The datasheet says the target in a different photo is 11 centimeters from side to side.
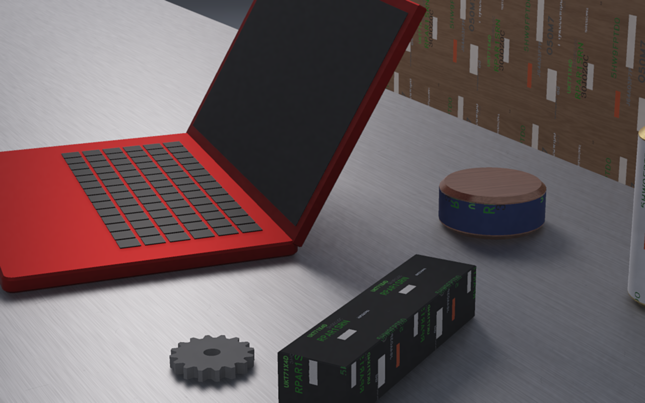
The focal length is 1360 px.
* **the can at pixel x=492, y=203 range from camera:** 105 centimeters
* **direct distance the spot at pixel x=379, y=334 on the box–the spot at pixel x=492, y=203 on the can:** 27 centimeters
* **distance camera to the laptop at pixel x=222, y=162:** 121 centimeters
